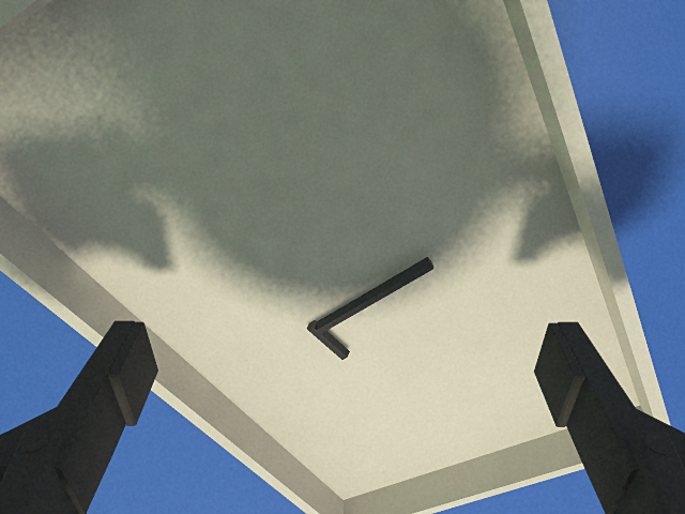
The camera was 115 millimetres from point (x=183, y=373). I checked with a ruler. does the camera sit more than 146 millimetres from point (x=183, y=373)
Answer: no
